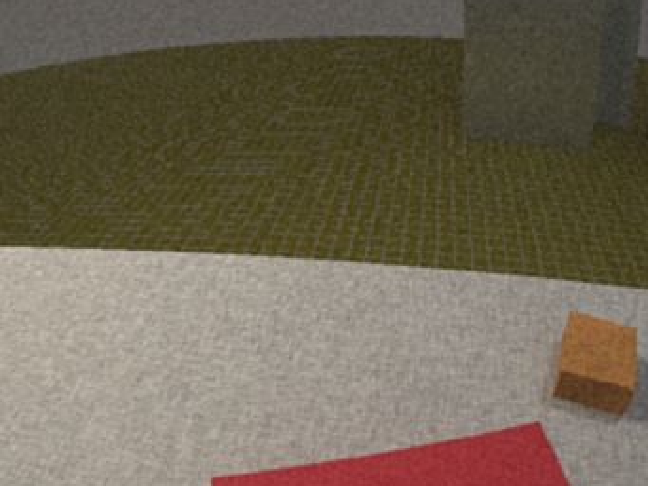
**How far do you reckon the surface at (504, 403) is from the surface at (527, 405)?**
1.6 cm

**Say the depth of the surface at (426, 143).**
253.9 cm

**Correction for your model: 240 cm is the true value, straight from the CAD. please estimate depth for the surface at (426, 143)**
240 cm

